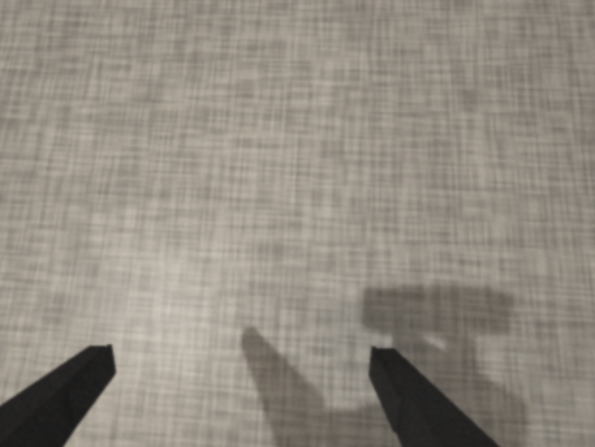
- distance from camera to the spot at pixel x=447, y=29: 24.5 cm
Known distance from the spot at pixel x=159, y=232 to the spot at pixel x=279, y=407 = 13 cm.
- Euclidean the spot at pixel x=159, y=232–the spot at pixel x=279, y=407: 13 cm
